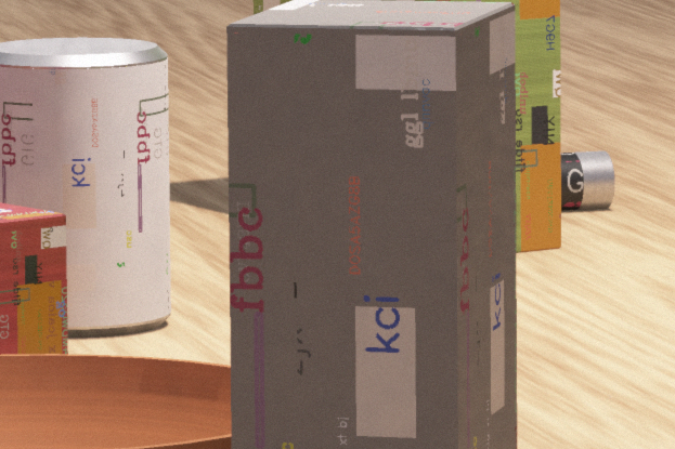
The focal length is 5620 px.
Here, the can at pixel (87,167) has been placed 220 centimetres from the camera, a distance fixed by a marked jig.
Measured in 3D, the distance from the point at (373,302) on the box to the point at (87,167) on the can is 59 centimetres.
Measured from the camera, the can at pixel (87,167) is 220 centimetres away.
